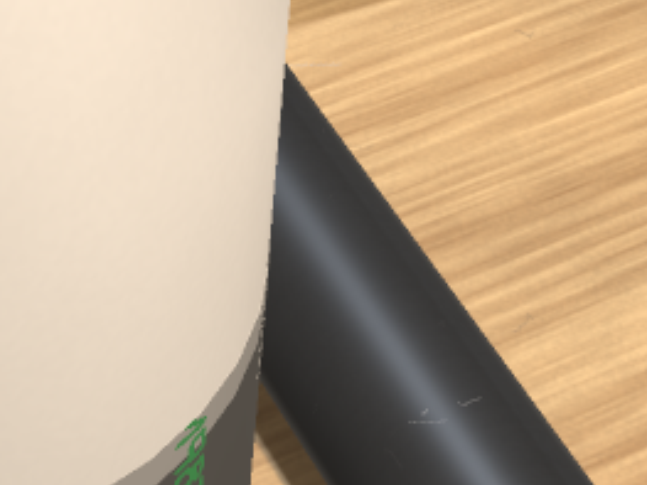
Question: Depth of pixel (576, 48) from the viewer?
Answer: It's roughly 39.1cm from the lens.

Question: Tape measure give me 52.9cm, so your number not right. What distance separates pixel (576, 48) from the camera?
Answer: The depth is 52.9cm.

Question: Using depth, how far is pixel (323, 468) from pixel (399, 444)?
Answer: Straight line: 2.1cm.

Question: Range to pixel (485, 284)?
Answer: 48.1cm.

